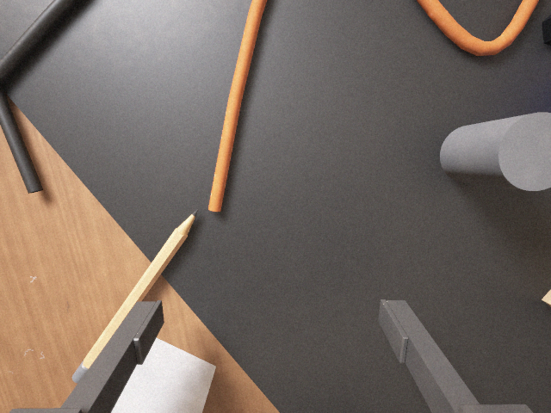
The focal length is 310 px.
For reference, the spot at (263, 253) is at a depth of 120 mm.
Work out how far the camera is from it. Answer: In camera coordinates, the spot at (263, 253) has a depth of 120 mm.
